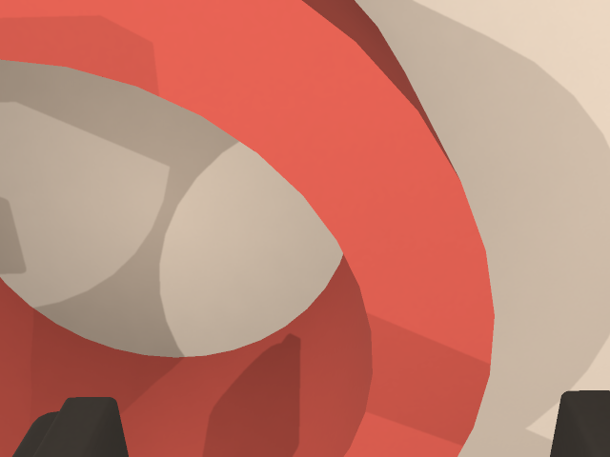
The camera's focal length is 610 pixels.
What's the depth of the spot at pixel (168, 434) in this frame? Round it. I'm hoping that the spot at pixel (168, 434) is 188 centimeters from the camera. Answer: About 12 centimeters.
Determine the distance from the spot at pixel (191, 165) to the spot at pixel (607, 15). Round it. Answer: Looks like 8 centimeters.
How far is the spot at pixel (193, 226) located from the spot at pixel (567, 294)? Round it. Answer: About 8 centimeters apart.
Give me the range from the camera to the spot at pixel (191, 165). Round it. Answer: 12 centimeters or so.
